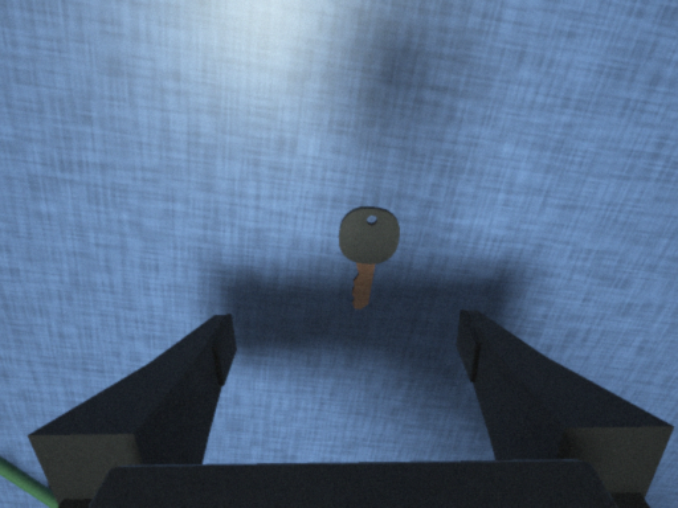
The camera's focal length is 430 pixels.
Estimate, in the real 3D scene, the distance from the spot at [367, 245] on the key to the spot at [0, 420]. 20 cm.
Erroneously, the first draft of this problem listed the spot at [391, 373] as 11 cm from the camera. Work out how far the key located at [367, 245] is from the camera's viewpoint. 16.9 cm.
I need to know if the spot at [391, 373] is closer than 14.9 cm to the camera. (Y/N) N.
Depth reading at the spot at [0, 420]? 21.1 cm.
